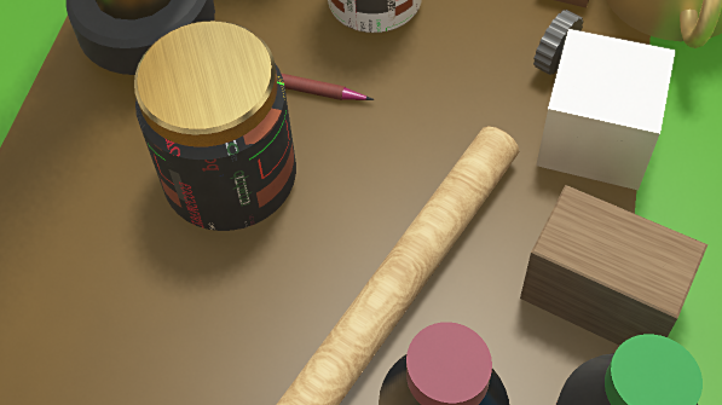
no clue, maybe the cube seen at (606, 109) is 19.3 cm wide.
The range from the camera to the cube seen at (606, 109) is 52.4 cm.
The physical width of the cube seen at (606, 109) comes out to 5.6 cm.
